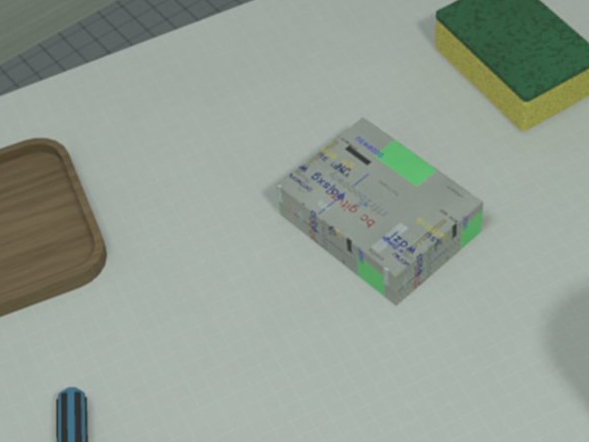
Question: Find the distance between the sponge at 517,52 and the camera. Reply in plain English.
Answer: Depth: 0.772 m.

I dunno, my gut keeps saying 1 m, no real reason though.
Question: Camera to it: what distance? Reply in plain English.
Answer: About 0.772 m.

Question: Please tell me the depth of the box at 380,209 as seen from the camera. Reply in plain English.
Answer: Depth: 0.713 m.

